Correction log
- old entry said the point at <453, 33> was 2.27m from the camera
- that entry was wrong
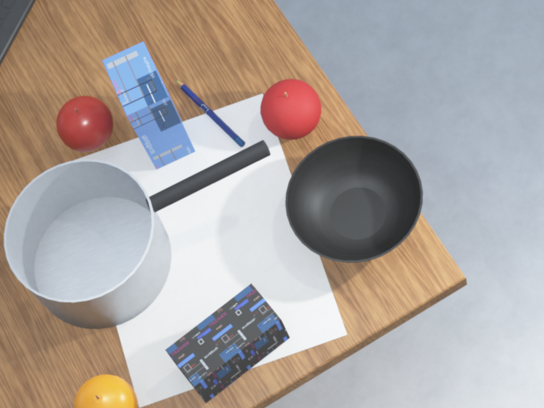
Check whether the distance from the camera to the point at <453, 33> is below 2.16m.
No.

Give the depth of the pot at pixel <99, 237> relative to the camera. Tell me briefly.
Close to 2.08m.

